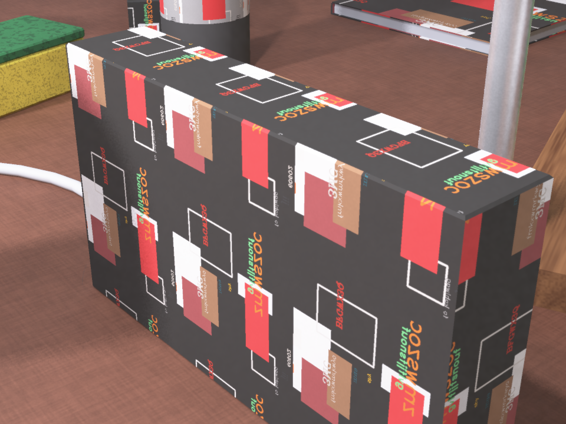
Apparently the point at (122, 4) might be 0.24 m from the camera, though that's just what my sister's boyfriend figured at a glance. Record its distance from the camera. 0.77 m
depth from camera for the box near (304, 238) 0.244 m
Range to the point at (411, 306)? 0.219 m
